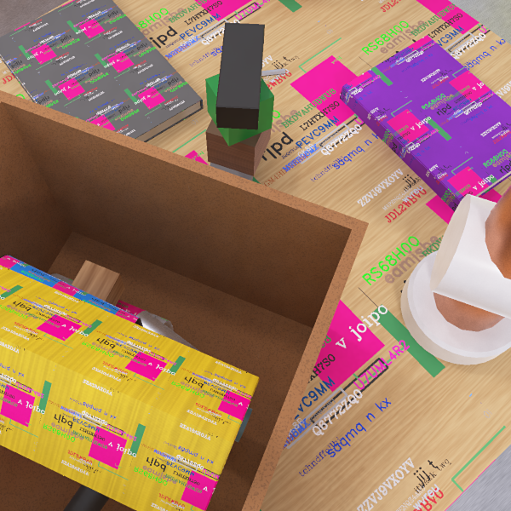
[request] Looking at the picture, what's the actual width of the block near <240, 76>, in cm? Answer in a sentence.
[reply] The true width of the block near <240, 76> is 3.7 centimeters.
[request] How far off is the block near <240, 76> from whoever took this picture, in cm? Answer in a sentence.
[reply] Relative to the camera, the block near <240, 76> sits at a depth of 53.5 centimeters.
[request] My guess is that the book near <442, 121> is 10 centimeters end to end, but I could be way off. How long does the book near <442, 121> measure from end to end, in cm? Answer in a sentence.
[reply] The overall length of the book near <442, 121> works out to 20.3 centimeters.
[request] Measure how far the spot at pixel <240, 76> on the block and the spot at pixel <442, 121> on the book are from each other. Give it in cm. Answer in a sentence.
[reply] Measured point to point, the spot at pixel <240, 76> on the block and the spot at pixel <442, 121> on the book are 27.8 centimeters apart.
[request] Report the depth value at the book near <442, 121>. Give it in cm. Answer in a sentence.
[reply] The camera sees the book near <442, 121> at a depth of 68 centimeters.
